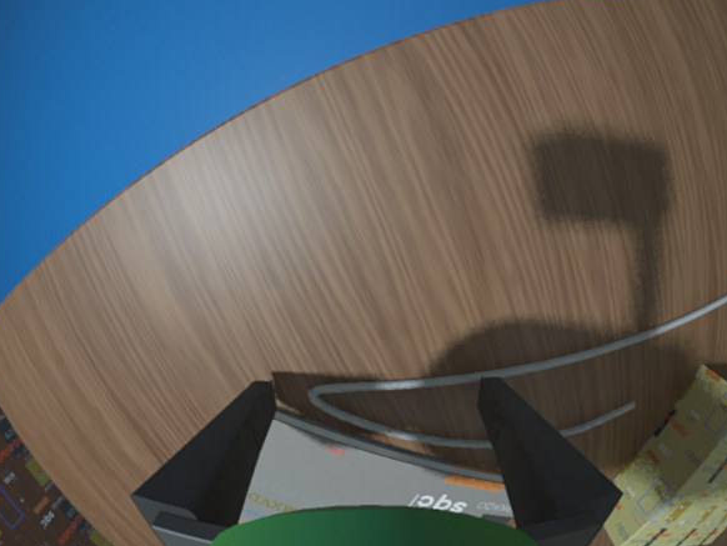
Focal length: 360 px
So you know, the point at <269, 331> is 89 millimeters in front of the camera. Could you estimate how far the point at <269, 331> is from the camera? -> 89 millimeters
